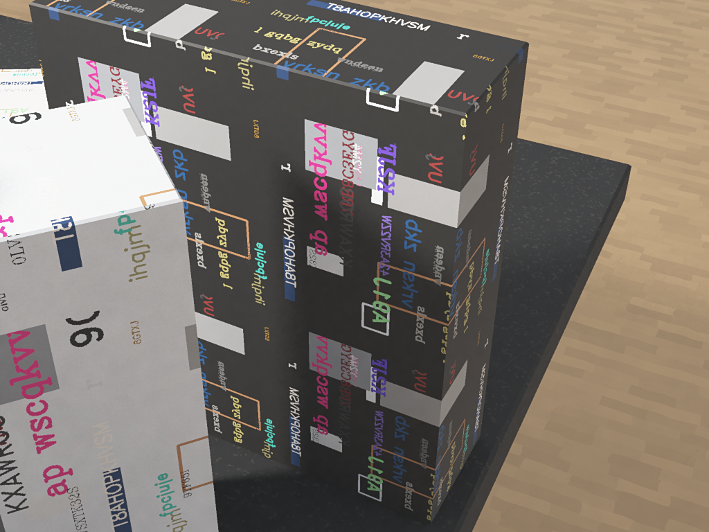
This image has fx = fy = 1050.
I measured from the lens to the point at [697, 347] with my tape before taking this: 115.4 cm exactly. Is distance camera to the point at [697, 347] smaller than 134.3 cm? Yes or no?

Yes

